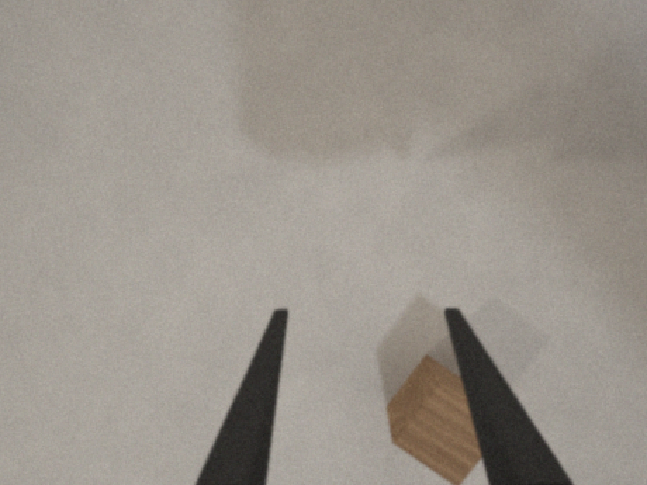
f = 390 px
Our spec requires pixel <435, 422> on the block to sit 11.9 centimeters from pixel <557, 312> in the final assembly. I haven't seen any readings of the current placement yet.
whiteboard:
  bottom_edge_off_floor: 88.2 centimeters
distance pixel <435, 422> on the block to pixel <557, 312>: 10.9 centimeters.
